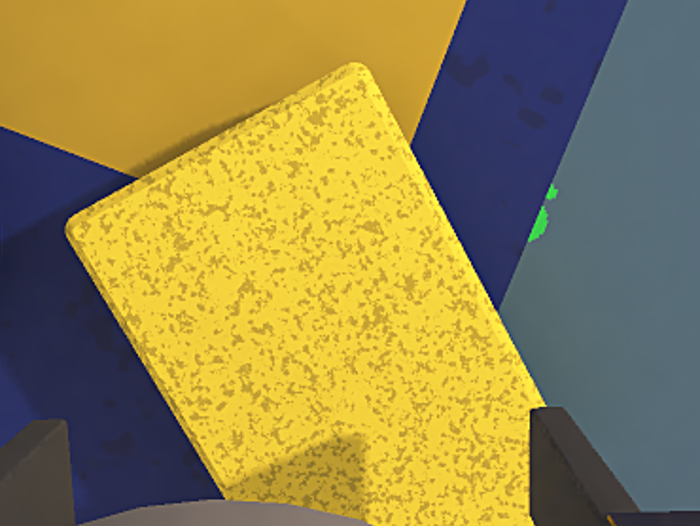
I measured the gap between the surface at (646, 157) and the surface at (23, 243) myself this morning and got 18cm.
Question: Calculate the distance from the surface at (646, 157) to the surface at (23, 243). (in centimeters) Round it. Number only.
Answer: 18

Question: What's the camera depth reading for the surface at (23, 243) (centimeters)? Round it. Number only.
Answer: 26

